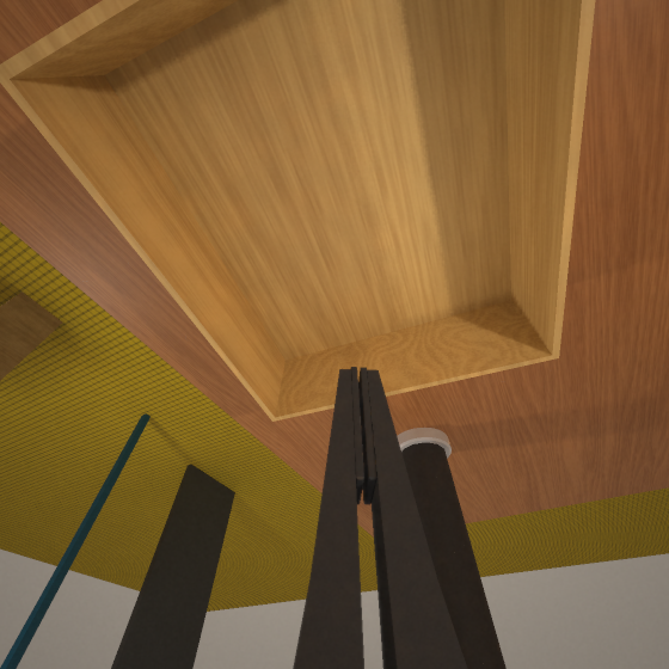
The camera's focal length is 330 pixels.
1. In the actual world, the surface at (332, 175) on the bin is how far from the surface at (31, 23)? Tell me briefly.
approx 217 millimetres
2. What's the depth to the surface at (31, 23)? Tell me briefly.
Estimated at 213 millimetres.
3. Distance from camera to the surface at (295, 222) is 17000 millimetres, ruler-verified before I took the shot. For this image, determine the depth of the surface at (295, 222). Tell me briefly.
That 17000 millimetres doesn't fit this picture. I'd estimate 293 millimetres.
